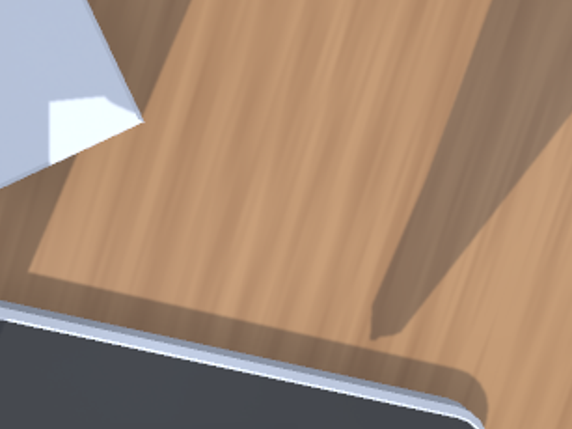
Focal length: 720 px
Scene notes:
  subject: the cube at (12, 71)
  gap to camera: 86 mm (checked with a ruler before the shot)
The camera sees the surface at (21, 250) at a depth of 112 mm.
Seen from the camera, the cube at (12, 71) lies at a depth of 86 mm.
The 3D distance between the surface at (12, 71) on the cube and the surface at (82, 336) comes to 44 mm.
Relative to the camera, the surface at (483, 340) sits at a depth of 132 mm.
